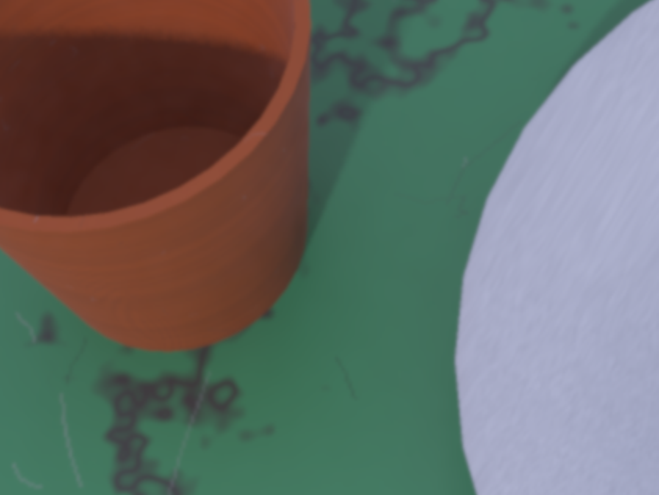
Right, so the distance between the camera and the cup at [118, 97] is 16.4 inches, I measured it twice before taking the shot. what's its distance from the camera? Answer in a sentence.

The distance between the lens and the cup at [118, 97] is 16.4 inches.

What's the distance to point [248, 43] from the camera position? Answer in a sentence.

The range from the camera to point [248, 43] is 15.4 inches.

